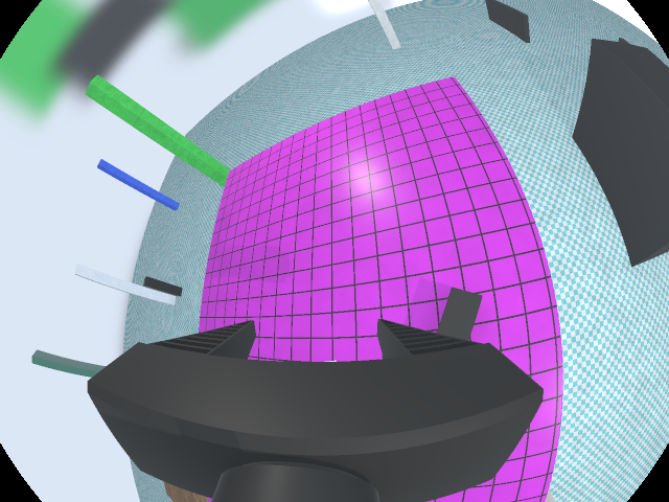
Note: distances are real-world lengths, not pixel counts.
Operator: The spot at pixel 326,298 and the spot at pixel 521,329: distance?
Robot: 322 millimetres
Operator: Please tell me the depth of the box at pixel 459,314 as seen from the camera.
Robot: 262 millimetres
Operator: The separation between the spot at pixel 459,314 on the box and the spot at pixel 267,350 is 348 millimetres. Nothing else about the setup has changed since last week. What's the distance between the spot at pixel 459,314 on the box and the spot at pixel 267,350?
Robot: 348 millimetres
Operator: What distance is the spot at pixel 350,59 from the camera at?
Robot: 1910 millimetres
